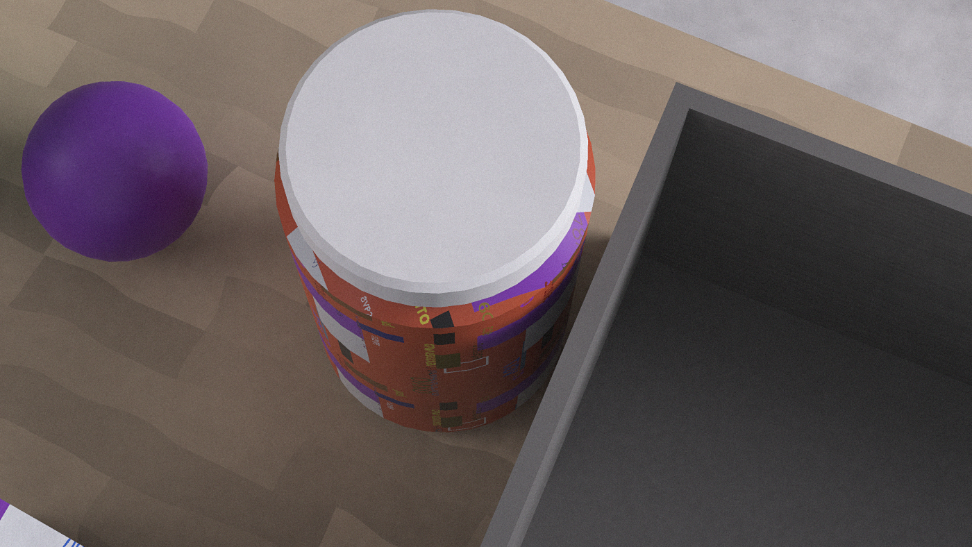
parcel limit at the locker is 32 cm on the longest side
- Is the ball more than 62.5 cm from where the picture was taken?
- No.
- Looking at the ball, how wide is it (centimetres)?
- 5.8 cm.
